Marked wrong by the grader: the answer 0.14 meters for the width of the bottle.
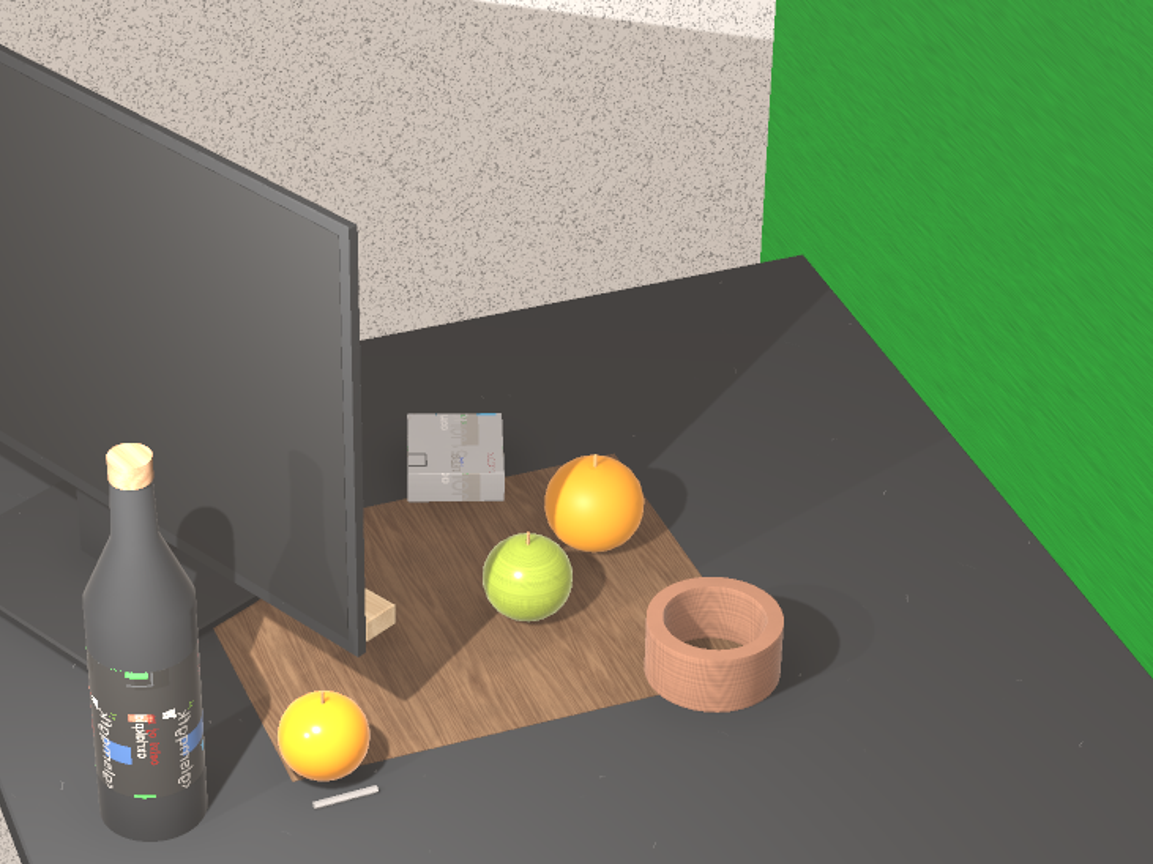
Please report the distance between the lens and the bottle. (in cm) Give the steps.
Physical size ≈ 7.4 cm
Edges: (87, 646), (197, 638)
Apparent size = √((197 − 87)² + (646 − 638)²) = 110 px
Focal length ≈ 3500 px
Distance = focal length × physical size / apparent size = 3500 × 7.4 / 110 = 235.5 cm
